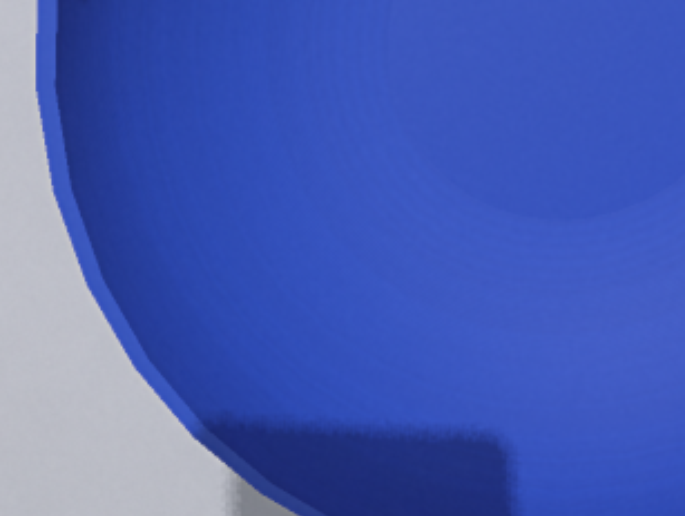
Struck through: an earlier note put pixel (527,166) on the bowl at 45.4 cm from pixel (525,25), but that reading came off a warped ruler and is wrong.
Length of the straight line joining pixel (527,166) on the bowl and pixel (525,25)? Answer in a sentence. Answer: A straight line from pixel (527,166) on the bowl to pixel (525,25) would be 3.1 cm long.
